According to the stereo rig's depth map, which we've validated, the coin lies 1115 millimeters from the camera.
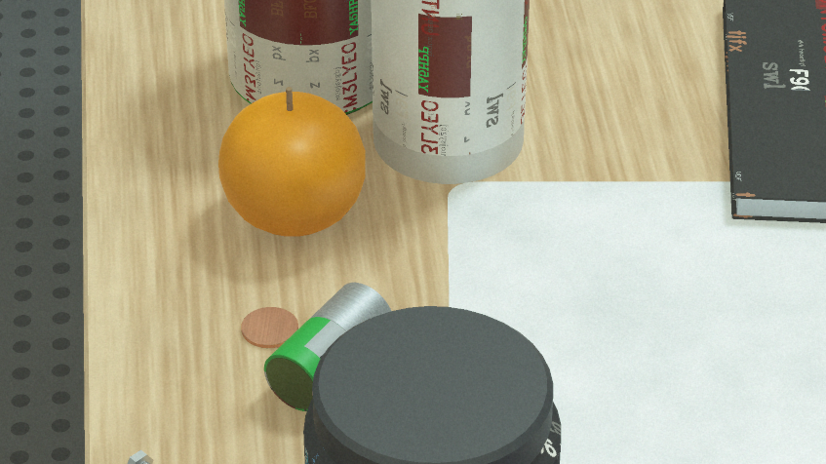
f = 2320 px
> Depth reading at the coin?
1115 millimeters
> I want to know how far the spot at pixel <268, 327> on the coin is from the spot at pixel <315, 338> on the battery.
56 millimeters
